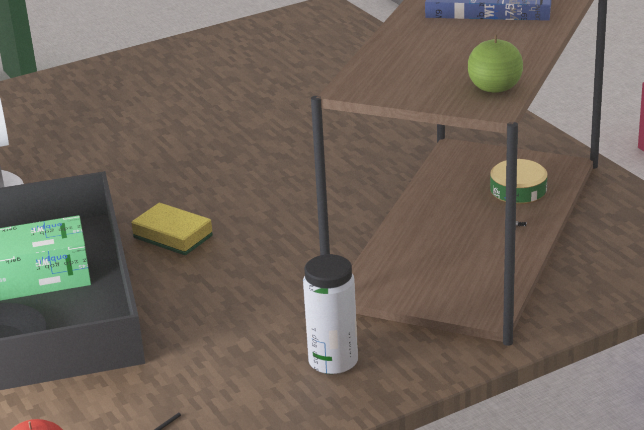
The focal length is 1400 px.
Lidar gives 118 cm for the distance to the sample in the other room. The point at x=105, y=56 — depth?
267 cm.
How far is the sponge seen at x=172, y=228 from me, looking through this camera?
205 cm.
